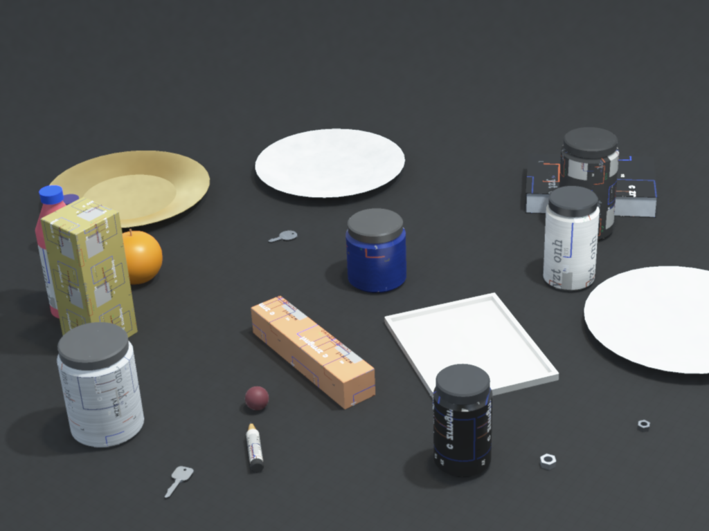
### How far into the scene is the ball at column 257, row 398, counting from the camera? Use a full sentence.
In camera coordinates, the ball at column 257, row 398 has a depth of 5.1 feet.

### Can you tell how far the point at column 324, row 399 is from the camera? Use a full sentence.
The distance between the lens and the point at column 324, row 399 is 5.2 feet.

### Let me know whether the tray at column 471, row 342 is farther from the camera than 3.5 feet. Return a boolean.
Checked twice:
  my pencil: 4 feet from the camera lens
true

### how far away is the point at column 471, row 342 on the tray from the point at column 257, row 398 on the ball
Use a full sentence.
As the crow flies, the point at column 257, row 398 on the ball to the point at column 471, row 342 on the tray is 1 foot.

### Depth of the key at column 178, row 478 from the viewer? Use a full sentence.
The distance between the lens and the key at column 178, row 478 is 4.8 feet.

